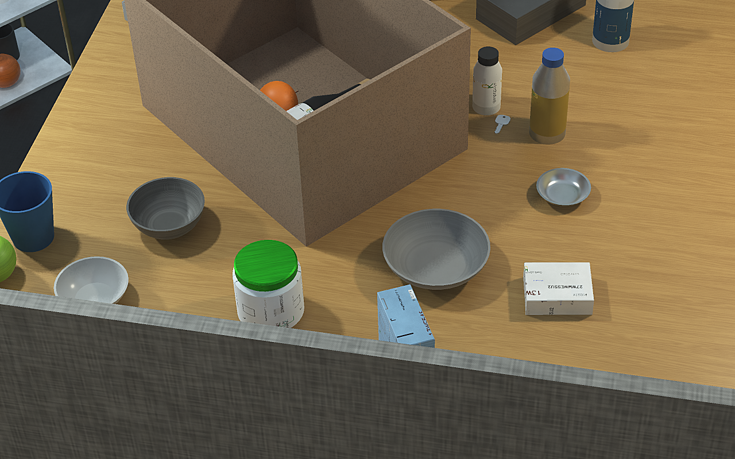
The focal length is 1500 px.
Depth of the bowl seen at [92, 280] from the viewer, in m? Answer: 2.01m
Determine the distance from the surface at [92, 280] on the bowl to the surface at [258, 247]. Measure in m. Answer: 0.25m
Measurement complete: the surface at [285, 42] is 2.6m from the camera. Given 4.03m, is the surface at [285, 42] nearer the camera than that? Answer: yep
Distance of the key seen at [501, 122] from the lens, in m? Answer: 2.43m
